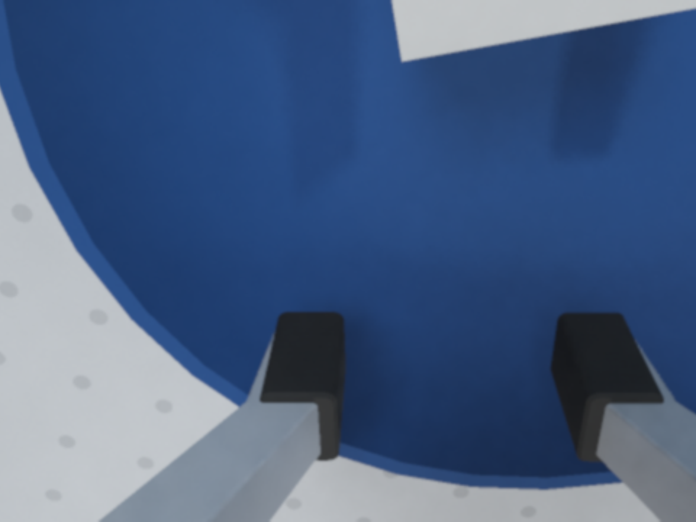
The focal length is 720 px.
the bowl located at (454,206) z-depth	132 mm
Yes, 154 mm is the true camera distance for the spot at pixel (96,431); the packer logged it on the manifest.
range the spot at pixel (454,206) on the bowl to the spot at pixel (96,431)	90 mm
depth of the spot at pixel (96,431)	154 mm
